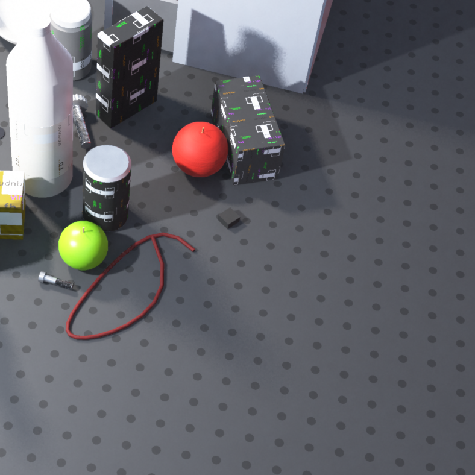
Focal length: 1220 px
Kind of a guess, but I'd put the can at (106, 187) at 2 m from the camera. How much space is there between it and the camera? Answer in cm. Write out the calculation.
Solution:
Physical size ~ 6.4 cm
Opposite edges: (83, 187), (129, 189)
Size in the image = sqrt((129 - 83)**2 + (189 - 187)**2) = 46 px
Depth = focal length * physical size / size in the image = 1220 * 6.4 / 46 = 169.7 cm
